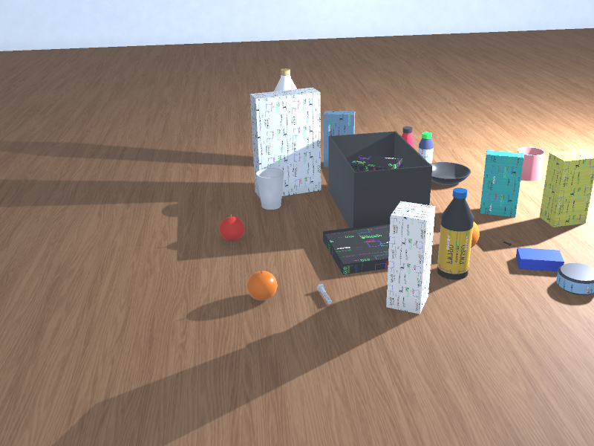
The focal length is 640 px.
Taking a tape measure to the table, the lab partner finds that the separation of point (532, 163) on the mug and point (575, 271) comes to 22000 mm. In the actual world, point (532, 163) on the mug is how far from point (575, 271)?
22000 mm can't be right. It looks like about 619 mm.
